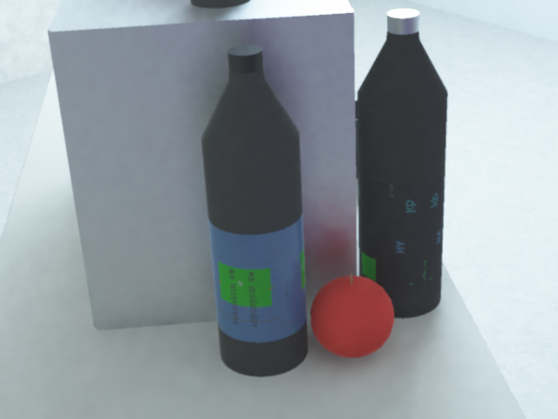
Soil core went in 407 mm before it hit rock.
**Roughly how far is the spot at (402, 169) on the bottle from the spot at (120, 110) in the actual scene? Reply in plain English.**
Straight-line distance, the spot at (402, 169) on the bottle to the spot at (120, 110): 274 mm.

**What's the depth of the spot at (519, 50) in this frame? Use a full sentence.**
The distance from the camera to the spot at (519, 50) is 4583 mm.

